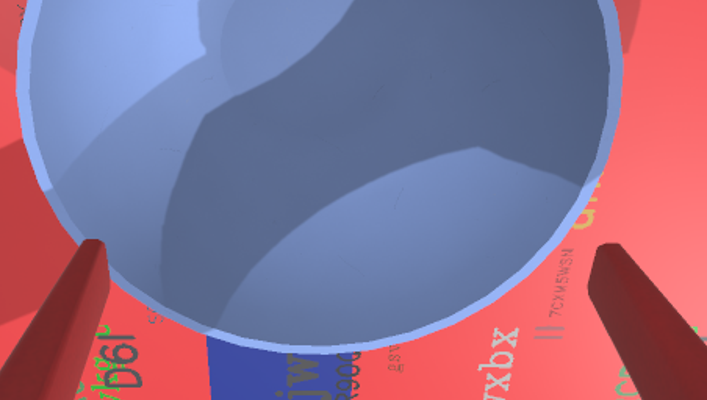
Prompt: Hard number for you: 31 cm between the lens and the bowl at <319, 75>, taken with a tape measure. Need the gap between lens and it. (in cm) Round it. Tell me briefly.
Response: You said it's 31 cm.

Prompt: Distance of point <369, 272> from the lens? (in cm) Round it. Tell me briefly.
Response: The depth is 31 cm.

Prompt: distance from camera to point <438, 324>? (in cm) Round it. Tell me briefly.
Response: It's 29 cm away.

